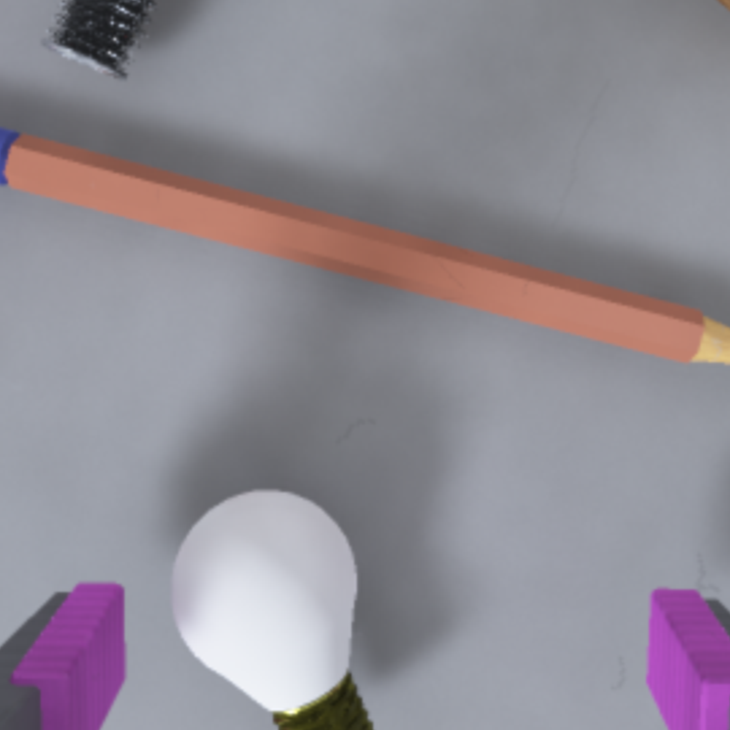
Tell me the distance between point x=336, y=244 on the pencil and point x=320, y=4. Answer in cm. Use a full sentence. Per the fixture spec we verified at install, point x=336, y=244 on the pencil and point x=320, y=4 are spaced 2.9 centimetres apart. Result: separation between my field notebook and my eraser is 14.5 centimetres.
A straight line from point x=336, y=244 on the pencil to point x=320, y=4 would be 2.9 centimetres long.

